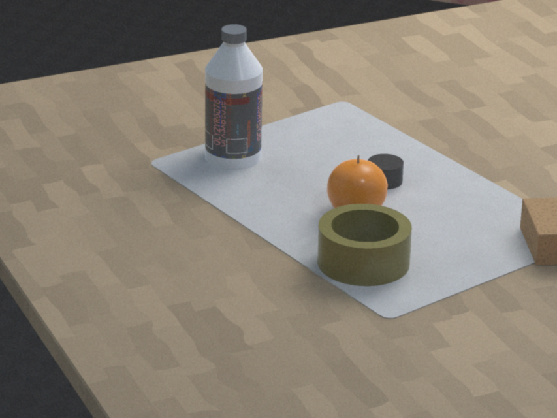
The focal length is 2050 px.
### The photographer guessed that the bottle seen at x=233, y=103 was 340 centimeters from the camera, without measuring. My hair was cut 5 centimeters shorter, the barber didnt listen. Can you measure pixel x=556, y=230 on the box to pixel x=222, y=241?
38 centimeters

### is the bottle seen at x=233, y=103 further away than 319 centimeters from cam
No

